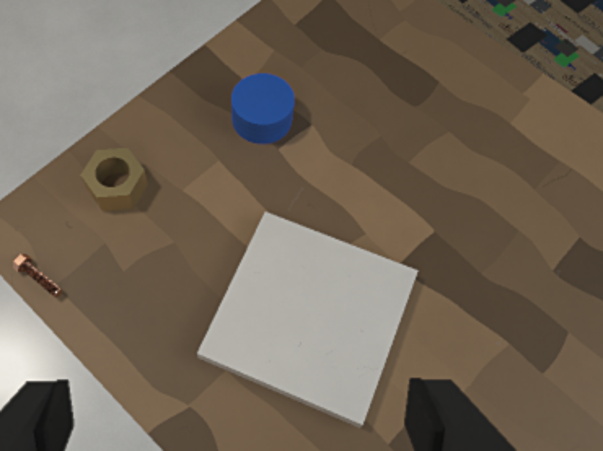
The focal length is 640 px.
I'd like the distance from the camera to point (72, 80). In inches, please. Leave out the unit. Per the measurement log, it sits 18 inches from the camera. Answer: 18
